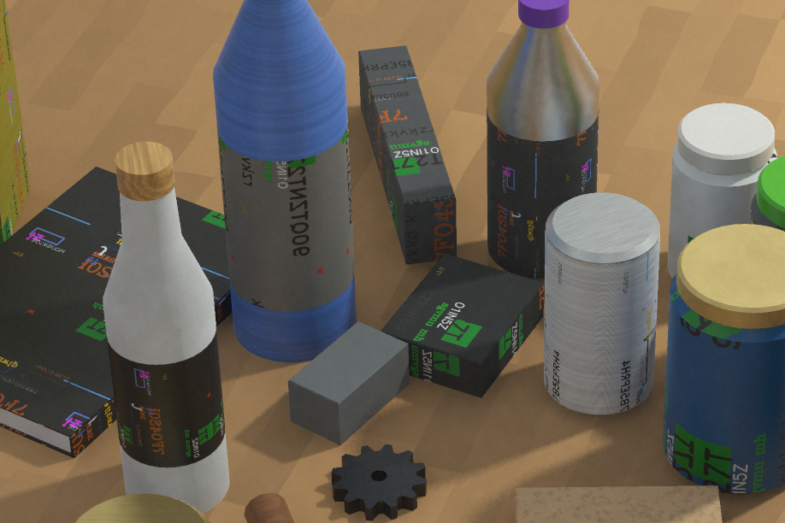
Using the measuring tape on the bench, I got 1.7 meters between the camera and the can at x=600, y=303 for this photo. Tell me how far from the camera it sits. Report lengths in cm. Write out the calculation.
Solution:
Distance from the camera = 170.0 cm (your figure)
So the depth is 170.0 cm.
